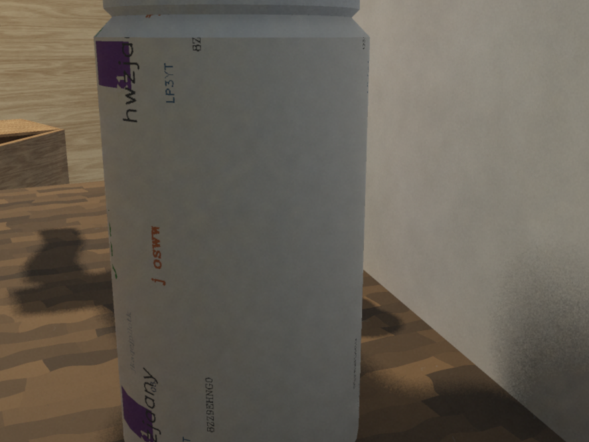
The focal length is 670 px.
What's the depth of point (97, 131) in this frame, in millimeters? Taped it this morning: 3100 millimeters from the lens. That's 3100 millimeters.
